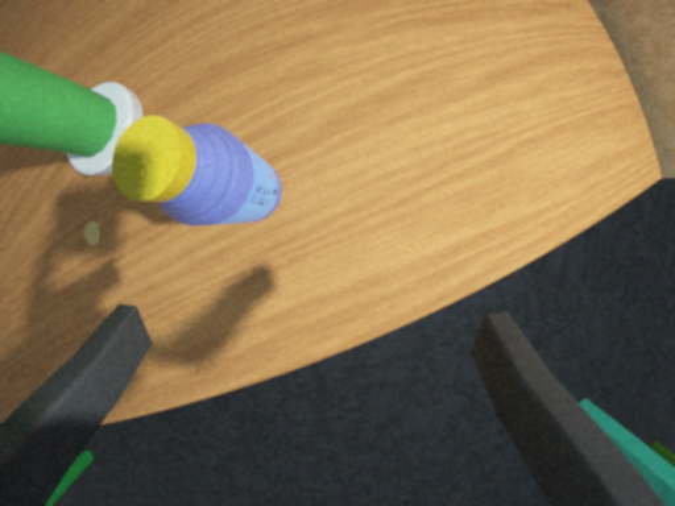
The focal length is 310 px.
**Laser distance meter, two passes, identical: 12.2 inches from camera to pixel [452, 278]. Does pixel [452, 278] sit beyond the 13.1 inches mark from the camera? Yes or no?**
No.

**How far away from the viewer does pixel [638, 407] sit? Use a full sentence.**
Pixel [638, 407] has a depth from the camera of 54.5 inches.

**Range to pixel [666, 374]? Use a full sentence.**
The camera sees pixel [666, 374] at a depth of 53.8 inches.

